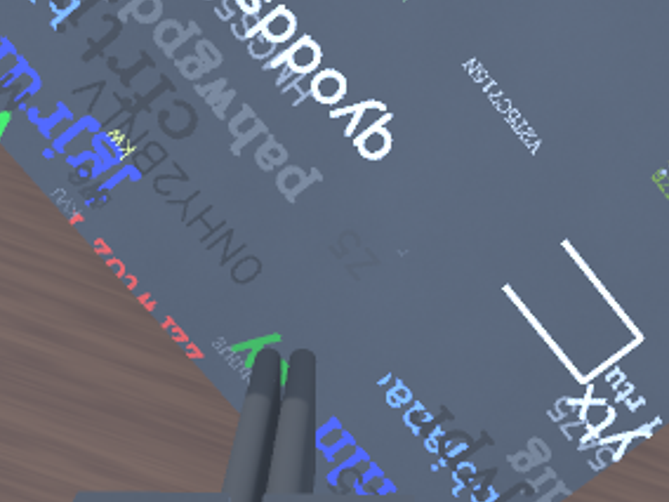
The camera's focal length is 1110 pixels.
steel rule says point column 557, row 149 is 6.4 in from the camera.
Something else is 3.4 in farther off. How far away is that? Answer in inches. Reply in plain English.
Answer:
That comes to 9.8 in.
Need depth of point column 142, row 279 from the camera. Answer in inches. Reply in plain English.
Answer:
Depth: 6.7 in.
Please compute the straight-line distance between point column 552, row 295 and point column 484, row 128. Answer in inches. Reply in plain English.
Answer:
I get 1.1 in.
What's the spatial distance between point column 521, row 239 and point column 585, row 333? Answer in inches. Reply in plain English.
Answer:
It comes to 0.7 in.
